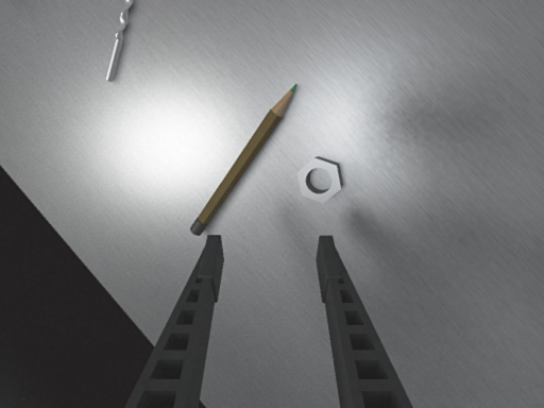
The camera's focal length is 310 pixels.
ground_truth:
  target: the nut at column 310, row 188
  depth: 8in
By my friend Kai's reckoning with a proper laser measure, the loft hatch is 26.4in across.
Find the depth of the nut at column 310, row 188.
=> The camera is 8in from the nut at column 310, row 188.
